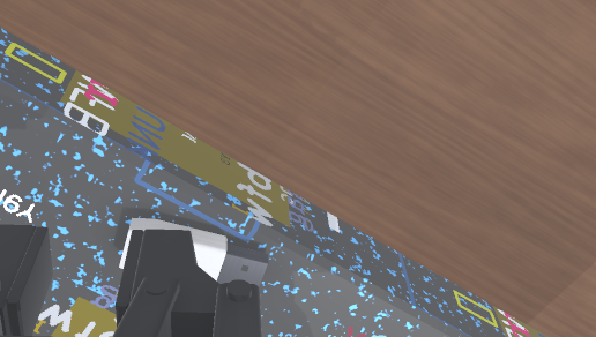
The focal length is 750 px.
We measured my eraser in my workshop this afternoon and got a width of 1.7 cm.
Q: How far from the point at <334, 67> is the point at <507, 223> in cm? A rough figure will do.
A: Straight line: 34 cm.
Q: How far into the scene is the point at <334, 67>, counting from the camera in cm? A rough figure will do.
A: The camera is 91 cm from the point at <334, 67>.
